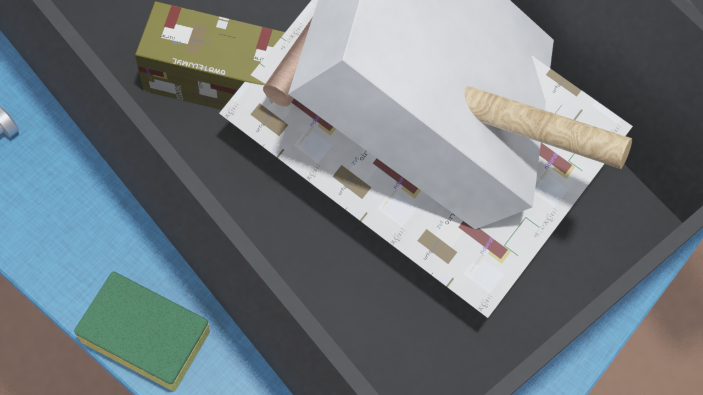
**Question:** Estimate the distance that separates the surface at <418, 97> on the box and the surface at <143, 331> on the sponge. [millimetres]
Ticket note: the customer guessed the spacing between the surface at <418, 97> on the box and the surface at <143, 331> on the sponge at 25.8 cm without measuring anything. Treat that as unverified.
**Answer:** The Euclidean distance from the surface at <418, 97> on the box to the surface at <143, 331> on the sponge measures 303 millimetres.

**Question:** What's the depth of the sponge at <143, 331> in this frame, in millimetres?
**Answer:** The depth at the sponge at <143, 331> is 821 millimetres.

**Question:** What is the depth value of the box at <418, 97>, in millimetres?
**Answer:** The depth of the box at <418, 97> is 745 millimetres.

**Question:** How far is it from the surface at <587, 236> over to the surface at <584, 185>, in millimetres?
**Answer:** The vector from the surface at <587, 236> to the surface at <584, 185> has a length of 90 millimetres.

